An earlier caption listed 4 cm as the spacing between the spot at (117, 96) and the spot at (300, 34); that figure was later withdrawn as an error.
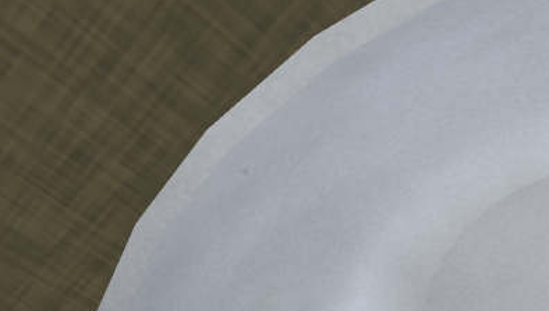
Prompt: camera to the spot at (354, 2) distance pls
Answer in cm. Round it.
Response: 11

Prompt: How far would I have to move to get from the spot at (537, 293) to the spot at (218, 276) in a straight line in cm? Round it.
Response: 6

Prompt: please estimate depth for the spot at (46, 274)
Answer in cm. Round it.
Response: 14

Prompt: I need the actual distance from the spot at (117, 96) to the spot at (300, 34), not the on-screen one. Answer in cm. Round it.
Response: 3

